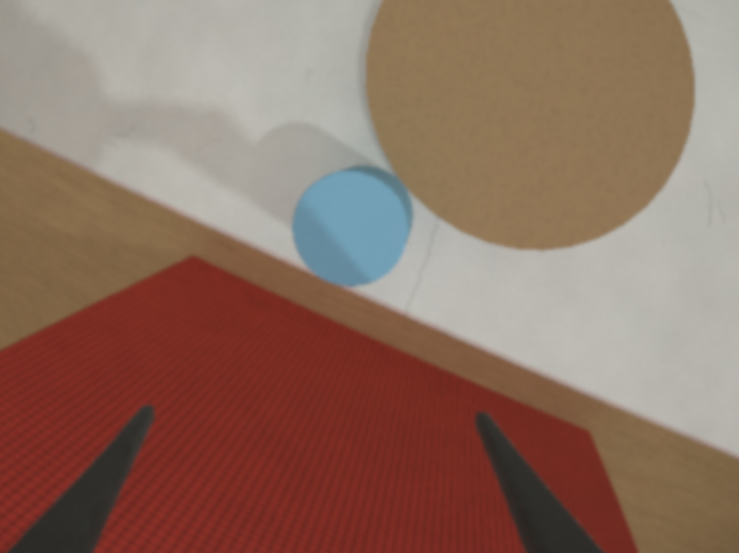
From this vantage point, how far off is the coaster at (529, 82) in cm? 16.8 cm.
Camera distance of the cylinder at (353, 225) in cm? 15.8 cm.
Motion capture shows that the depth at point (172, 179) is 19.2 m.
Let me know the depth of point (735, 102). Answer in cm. 16.4 cm.
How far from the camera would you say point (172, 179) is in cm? It looks closer to 19.2 cm, so I'd double-check that 19.2 m.
